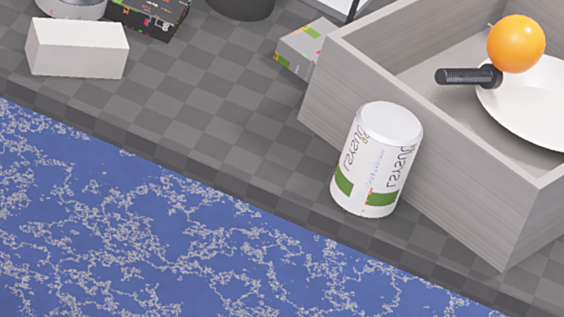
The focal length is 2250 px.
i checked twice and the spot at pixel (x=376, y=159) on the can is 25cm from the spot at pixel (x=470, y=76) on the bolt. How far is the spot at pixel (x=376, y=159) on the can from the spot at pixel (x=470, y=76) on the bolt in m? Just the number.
0.25
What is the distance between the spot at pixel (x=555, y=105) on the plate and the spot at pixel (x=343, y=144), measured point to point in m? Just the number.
0.29
